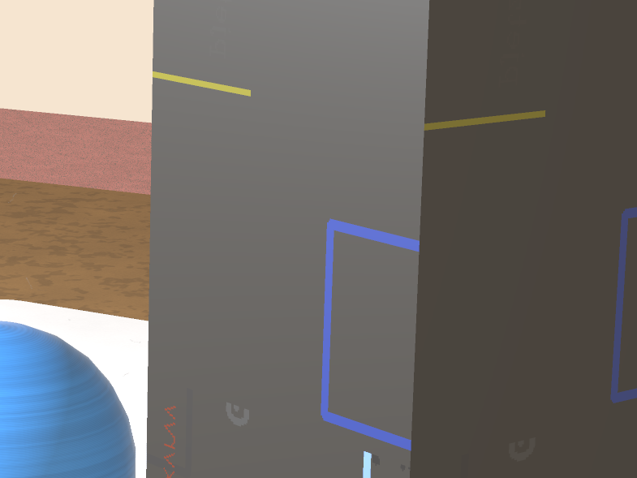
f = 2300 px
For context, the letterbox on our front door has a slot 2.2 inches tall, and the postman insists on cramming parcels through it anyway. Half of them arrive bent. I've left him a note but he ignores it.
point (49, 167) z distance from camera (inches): 194.4
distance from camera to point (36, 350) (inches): 21.2
